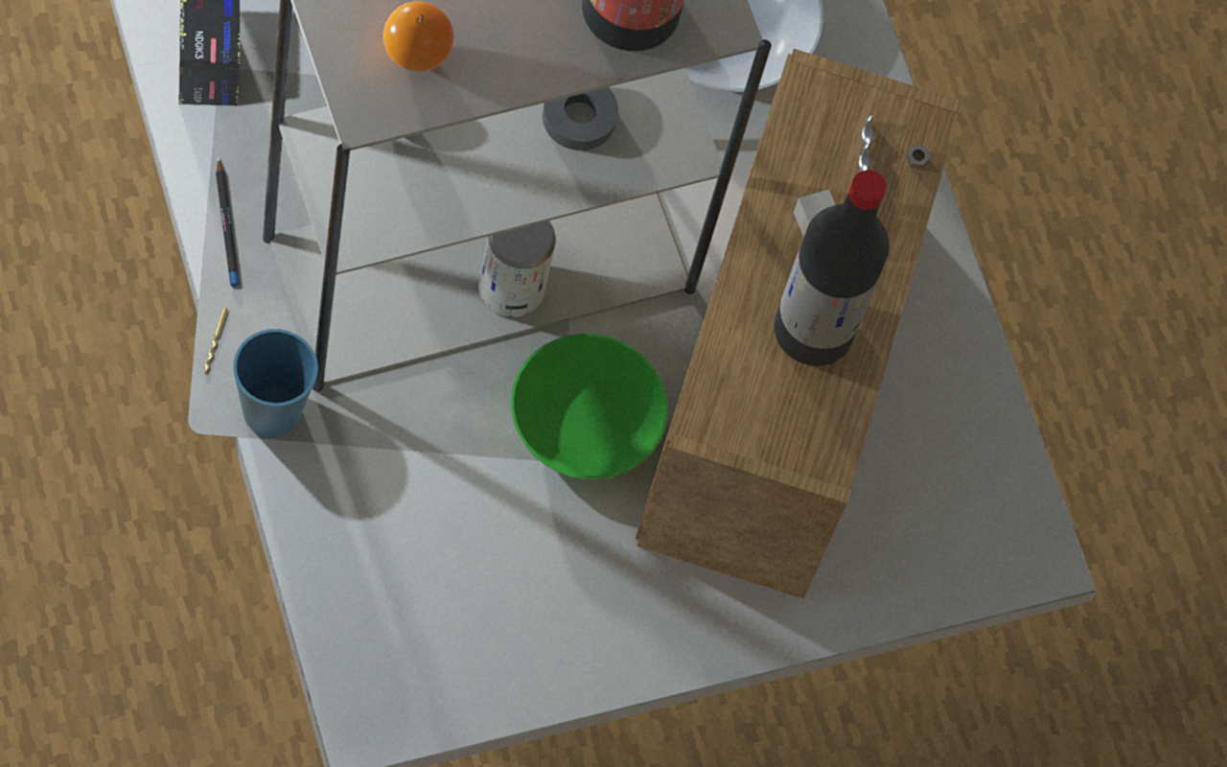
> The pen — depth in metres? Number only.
3.95
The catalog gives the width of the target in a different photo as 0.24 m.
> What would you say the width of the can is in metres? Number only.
0.06
